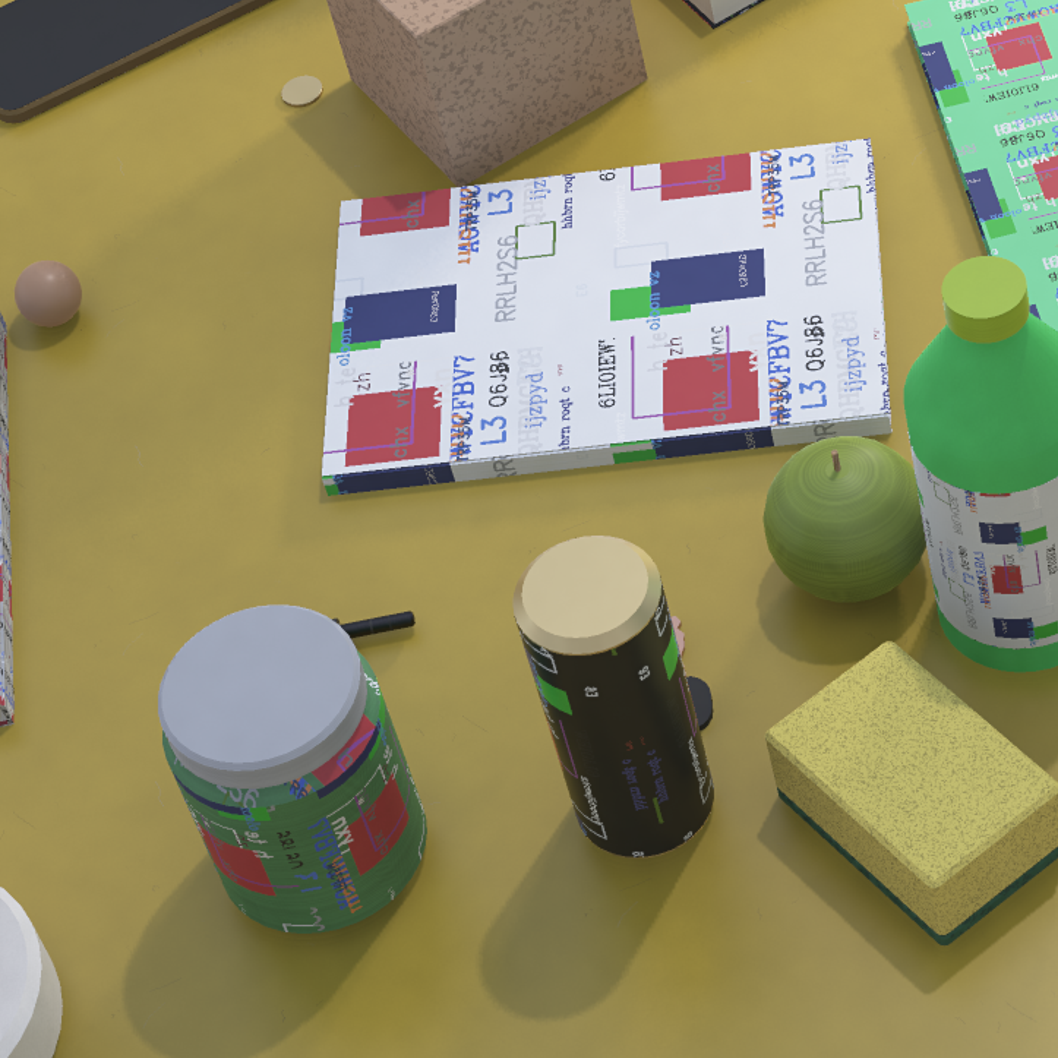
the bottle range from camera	1.29 m
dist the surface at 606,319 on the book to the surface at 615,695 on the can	0.29 m
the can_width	0.05 m
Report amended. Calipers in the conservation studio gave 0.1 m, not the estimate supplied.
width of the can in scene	0.1 m
